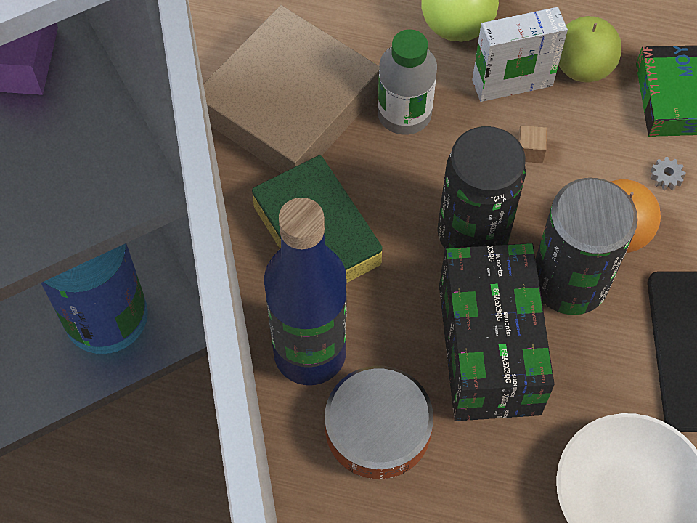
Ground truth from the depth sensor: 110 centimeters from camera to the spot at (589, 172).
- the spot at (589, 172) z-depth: 110 centimeters
